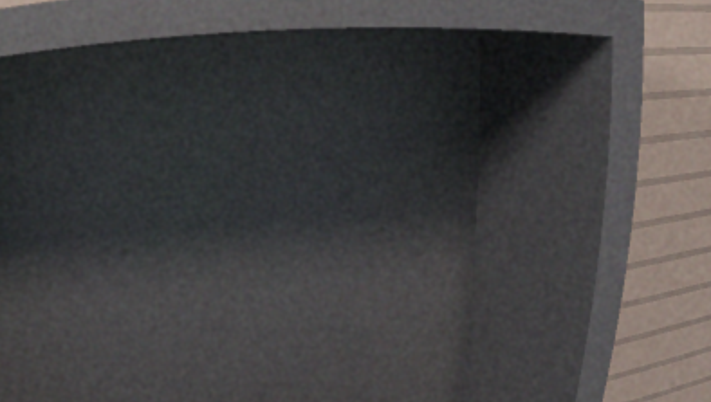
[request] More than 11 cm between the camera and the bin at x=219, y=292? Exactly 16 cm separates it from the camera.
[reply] Yes
